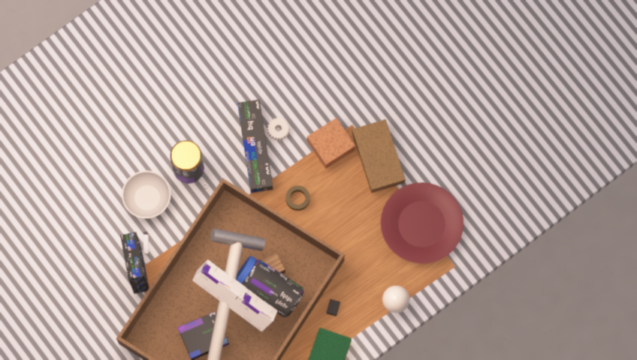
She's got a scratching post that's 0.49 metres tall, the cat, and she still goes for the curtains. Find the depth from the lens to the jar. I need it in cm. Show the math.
True size: about 13.7 cm
Edges: (241, 268), (297, 305)
Size in pixels = sqrt((297 - 241)^2 + (305 - 268)^2) = 67 px
Focal length: about 2420 px
Distance from the camera = focal length * true size / size in pixels = 2420 * 13.7 / 67 = 494.8 cm
